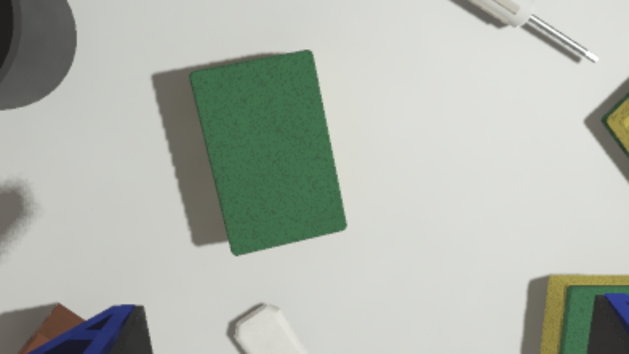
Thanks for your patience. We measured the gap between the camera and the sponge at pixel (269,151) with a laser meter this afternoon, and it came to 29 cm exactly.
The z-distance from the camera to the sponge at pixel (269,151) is 29 cm.
